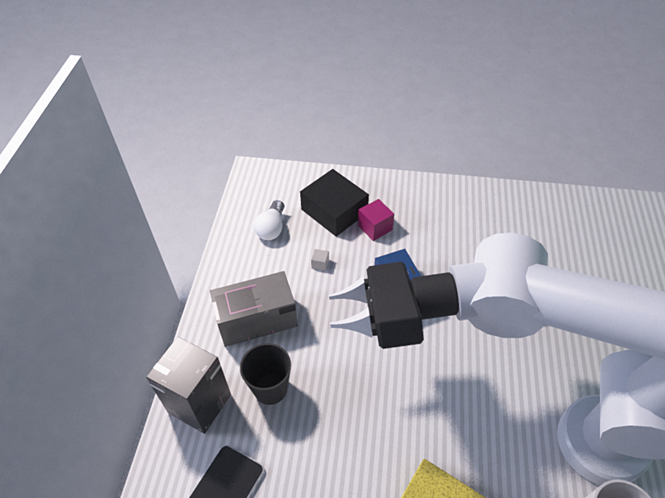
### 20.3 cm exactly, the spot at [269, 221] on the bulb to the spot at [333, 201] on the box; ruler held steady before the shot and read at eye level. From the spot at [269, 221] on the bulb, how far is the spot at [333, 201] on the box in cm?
20.3 cm

